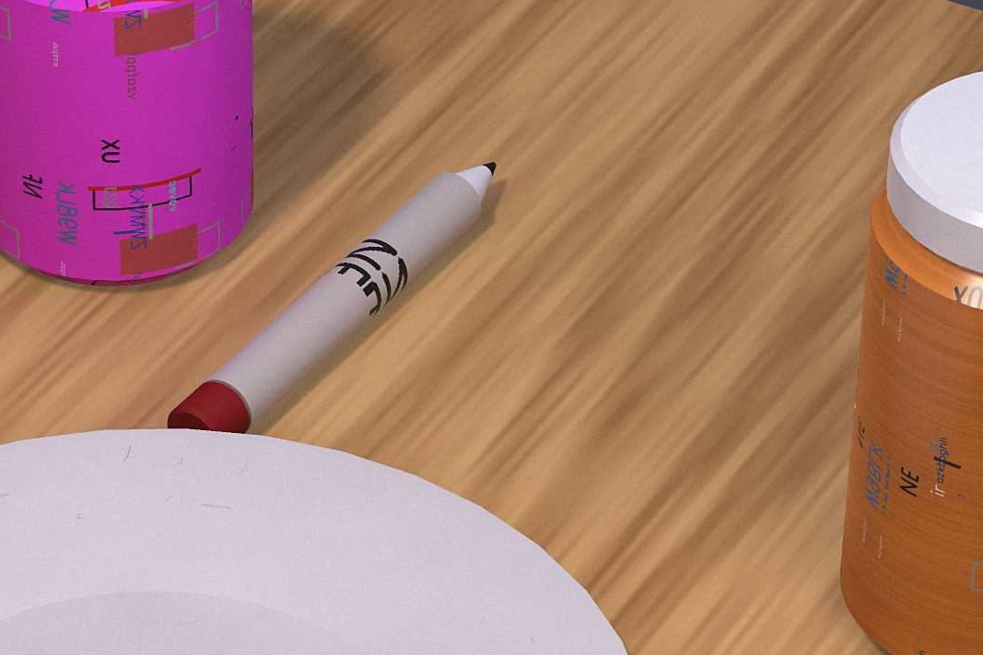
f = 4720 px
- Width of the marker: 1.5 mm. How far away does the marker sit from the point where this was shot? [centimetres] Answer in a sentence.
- I'd estimate 113.5 cm.
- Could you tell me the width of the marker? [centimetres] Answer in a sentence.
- That 1.5 mm doesn't fit this picture. I'd estimate 1.5 cm.
